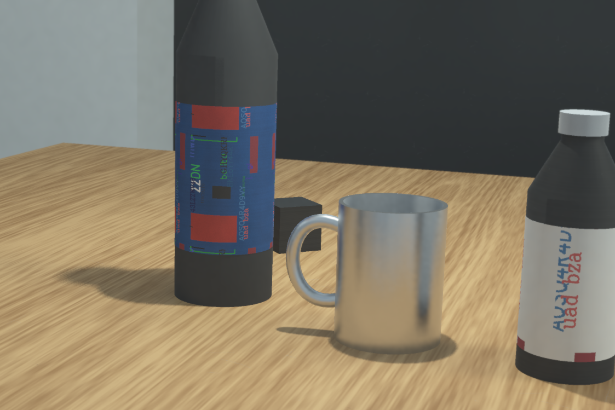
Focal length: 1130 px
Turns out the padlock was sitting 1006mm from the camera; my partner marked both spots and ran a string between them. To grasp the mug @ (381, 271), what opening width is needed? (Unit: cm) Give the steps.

Distance ≈ 77.2 cm
Edge pixels: (286, 267), (443, 276)
Size in pixels = √((443 - 286)² + (276 - 267)²) = 157 px
Actual size = distance × size in pixels / focal length = 77.2 × 157 / 1130 = 10.7 cm
